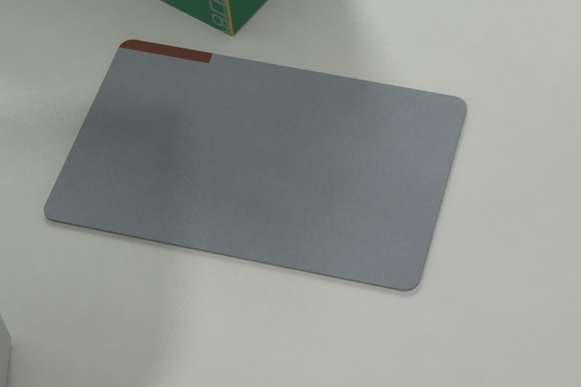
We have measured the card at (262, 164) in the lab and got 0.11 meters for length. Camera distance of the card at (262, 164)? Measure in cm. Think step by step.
Actual span = 11.0 cm (given)
Edges: (82, 124), (442, 196)
Apparent span = sqrt((442 - 82)^2 + (196 - 124)^2) = 367 px
Focal length ≈ 1480 px
Depth = focal length * actual span / apparent span = 1480 * 11.0 / 367 = 44.4 cm
